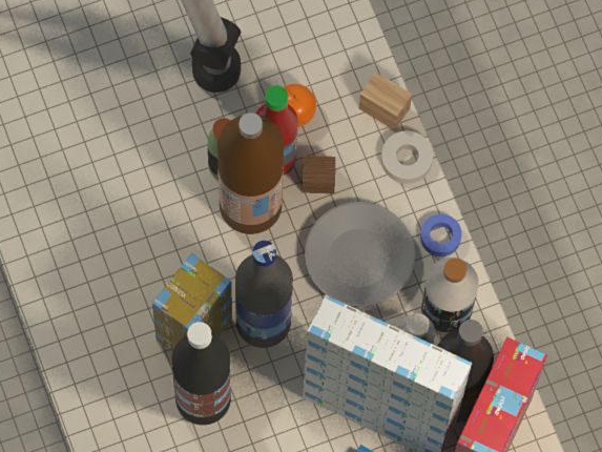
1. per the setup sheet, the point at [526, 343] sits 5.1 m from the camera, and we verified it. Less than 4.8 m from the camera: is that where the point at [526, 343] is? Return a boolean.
False
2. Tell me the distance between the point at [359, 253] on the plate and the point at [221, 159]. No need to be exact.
0.3 m.
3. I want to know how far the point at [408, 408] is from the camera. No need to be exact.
4.1 m.
